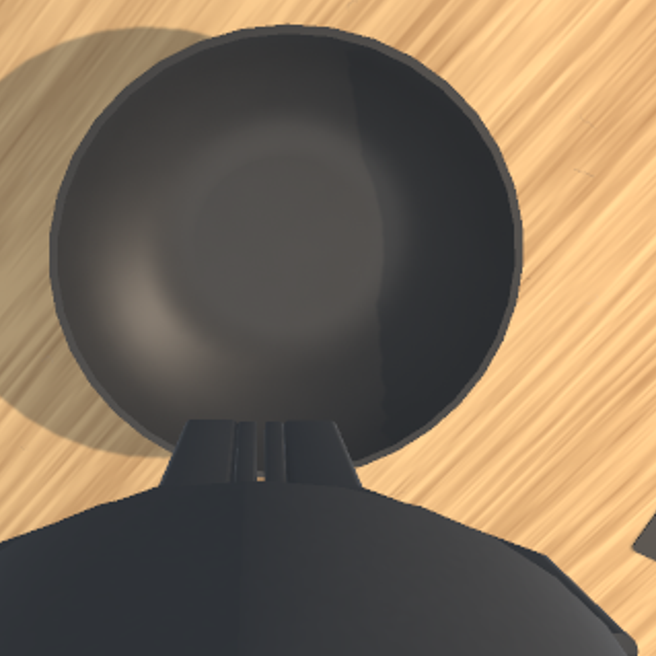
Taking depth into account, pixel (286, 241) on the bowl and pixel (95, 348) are 0.084 m apart.
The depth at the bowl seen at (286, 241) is 0.355 m.
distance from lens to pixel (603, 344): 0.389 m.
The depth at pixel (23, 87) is 0.328 m.
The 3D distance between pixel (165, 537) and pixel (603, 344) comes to 0.357 m.
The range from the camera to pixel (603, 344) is 0.389 m.
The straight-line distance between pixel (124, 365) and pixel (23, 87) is 0.11 m.
